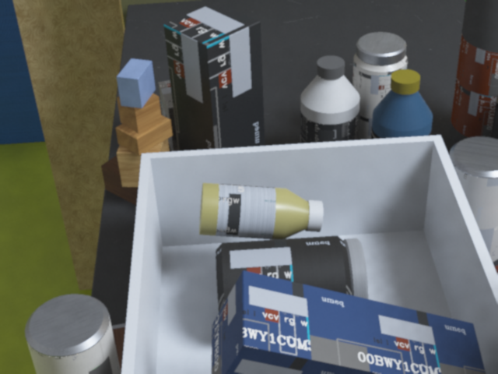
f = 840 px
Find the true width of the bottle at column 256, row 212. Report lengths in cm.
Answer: Approx. 4.7 cm
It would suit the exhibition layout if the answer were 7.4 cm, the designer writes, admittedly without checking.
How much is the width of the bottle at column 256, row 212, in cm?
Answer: Approx. 4.7 cm
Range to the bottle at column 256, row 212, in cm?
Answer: Approx. 77.9 cm
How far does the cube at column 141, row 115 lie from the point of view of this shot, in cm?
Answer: Approx. 88.9 cm
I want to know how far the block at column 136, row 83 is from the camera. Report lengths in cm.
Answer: Approx. 86 cm
